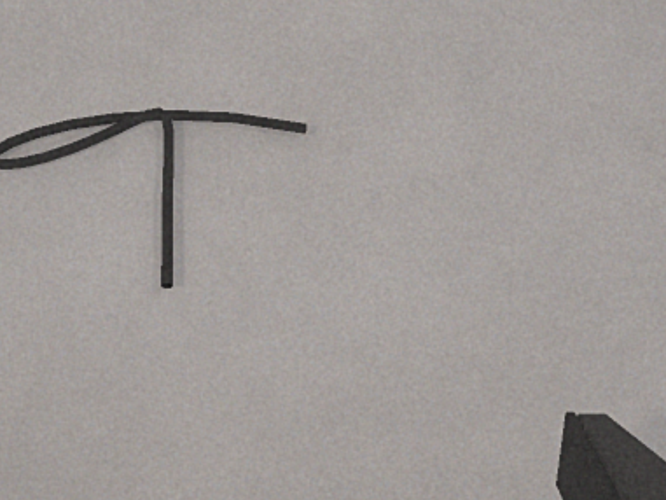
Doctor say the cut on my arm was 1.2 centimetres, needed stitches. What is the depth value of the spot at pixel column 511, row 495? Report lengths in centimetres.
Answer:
28.1
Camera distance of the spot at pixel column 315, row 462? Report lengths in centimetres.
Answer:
28.4
